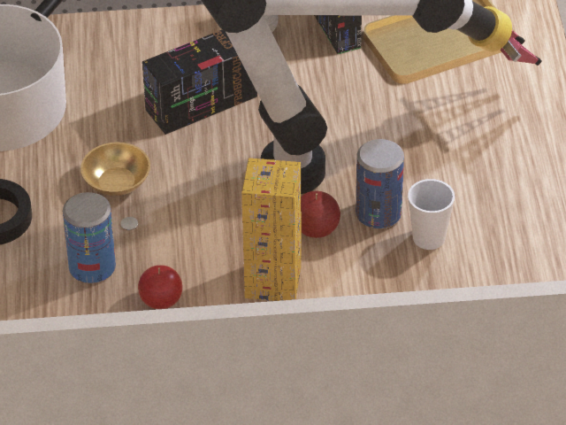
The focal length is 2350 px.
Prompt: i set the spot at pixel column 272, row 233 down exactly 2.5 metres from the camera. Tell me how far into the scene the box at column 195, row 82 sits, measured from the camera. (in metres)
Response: 2.73 metres

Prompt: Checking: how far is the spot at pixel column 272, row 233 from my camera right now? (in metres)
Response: 2.5 metres

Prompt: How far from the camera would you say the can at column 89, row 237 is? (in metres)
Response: 2.54 metres

